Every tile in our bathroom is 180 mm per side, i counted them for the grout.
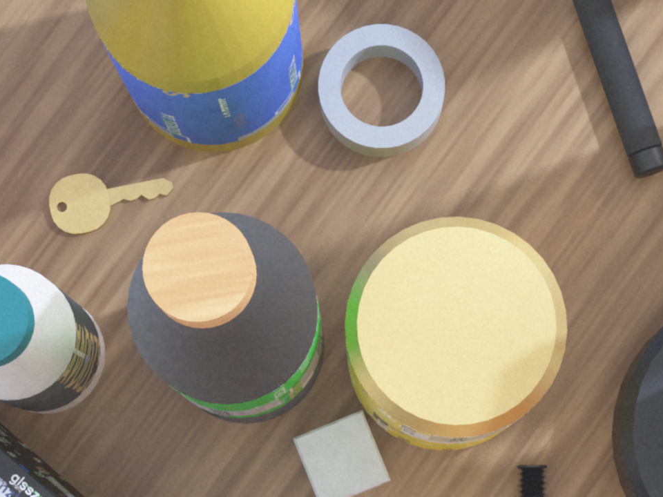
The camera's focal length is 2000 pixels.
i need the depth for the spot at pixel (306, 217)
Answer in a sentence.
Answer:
It's about 779 mm away.
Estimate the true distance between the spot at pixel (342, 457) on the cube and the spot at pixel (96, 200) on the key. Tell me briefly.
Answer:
Roughly 141 mm.
